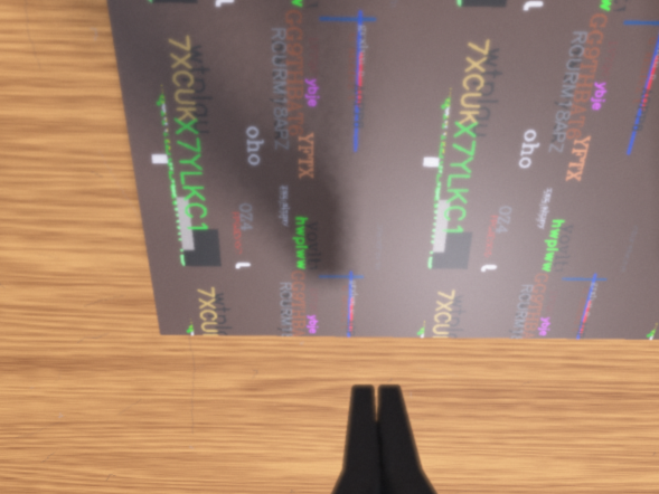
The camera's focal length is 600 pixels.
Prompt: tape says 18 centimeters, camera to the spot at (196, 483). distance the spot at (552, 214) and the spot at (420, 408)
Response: I get 7.2 centimeters.

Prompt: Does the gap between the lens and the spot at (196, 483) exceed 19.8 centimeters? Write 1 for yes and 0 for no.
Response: 0

